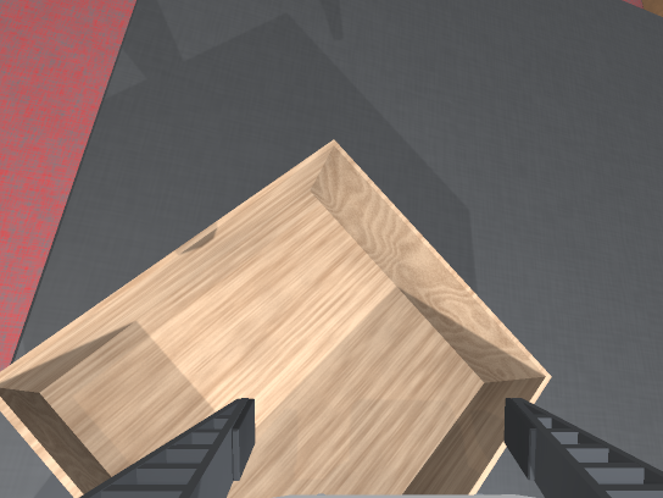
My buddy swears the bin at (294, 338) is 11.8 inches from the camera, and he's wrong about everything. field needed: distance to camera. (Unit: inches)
11.3 inches
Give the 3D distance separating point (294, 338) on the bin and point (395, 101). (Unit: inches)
8.6 inches
